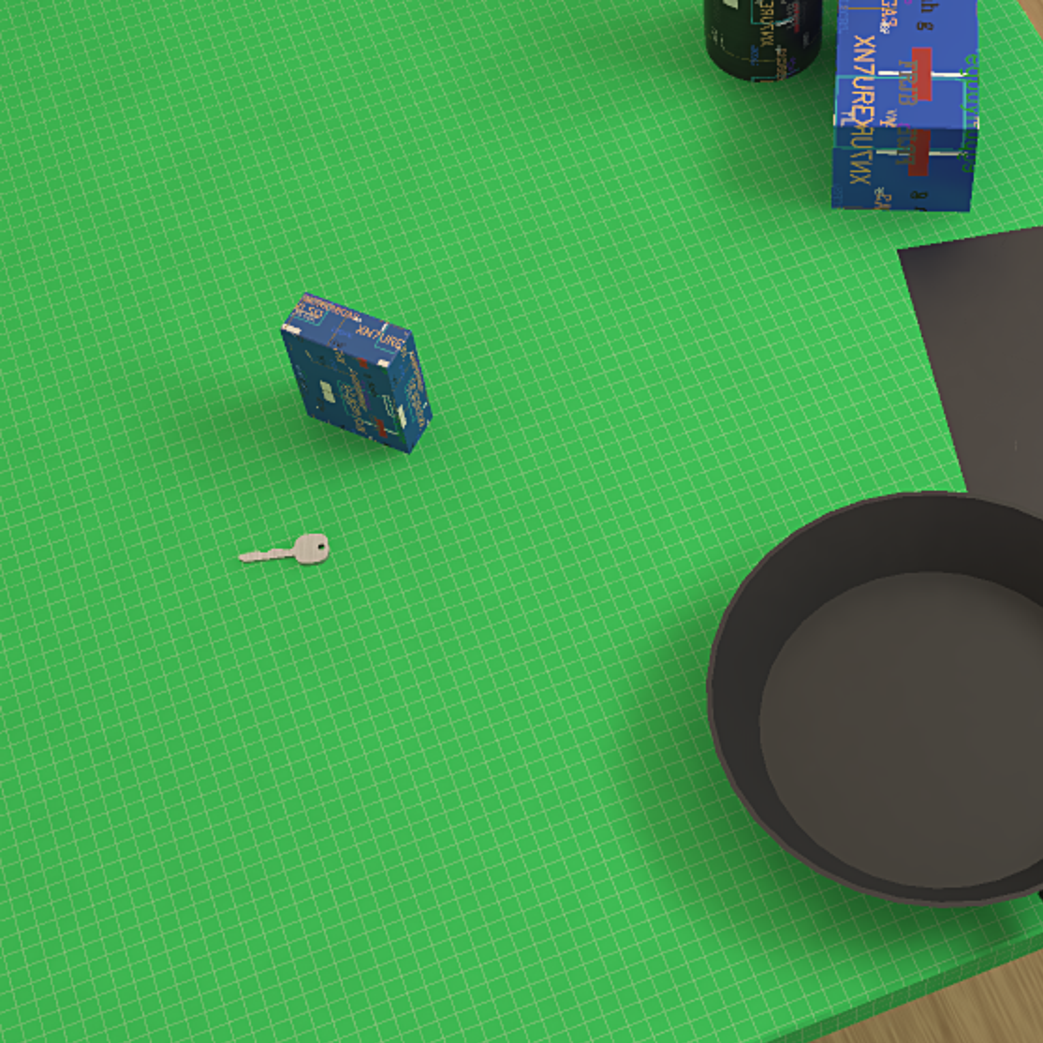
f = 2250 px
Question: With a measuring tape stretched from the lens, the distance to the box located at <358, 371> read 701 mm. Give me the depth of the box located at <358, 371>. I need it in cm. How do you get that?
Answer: Depth ~ 70.1 cm, as given
Answer: 70.1 cm
